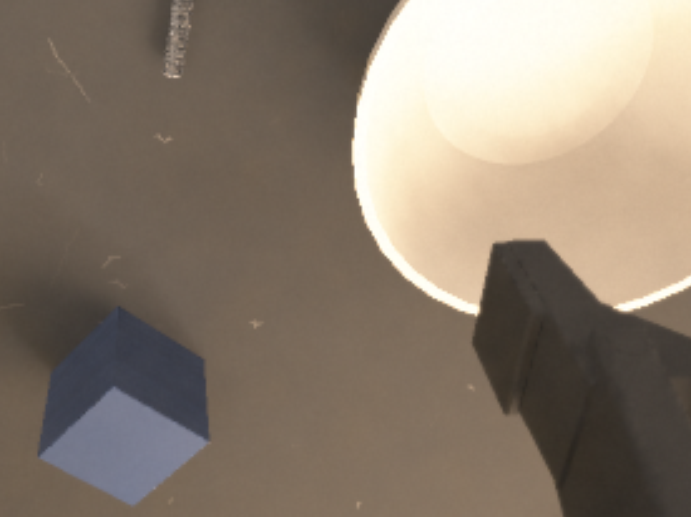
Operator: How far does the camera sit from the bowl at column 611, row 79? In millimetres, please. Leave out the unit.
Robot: 256
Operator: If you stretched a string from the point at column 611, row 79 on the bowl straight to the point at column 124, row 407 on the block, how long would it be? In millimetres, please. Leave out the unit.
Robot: 178
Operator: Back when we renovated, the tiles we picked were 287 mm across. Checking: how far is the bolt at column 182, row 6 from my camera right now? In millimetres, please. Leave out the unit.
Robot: 212
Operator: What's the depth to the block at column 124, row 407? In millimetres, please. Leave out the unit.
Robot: 249
